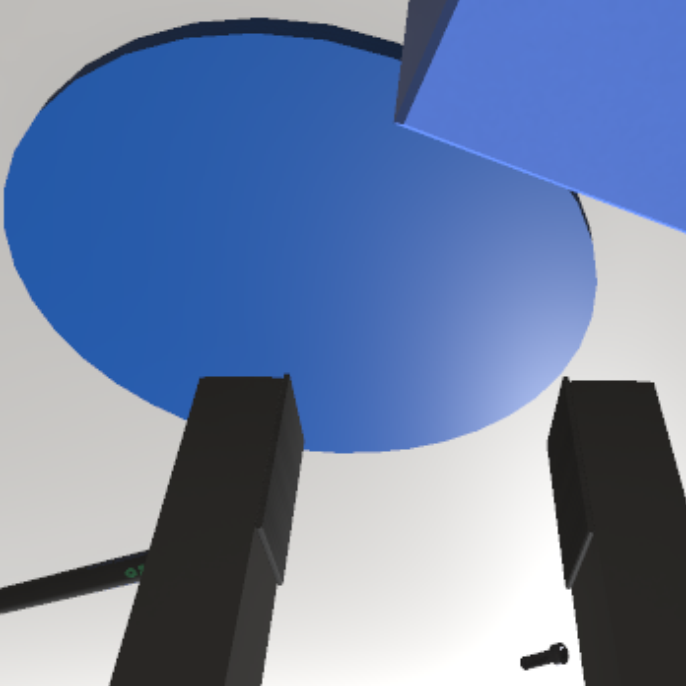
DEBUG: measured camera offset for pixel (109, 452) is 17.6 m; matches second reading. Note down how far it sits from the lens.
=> About 17.6 centimetres, going by the photo. Is 17.6 m a typo?
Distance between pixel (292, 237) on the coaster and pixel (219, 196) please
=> Approximately 1.2 centimetres.
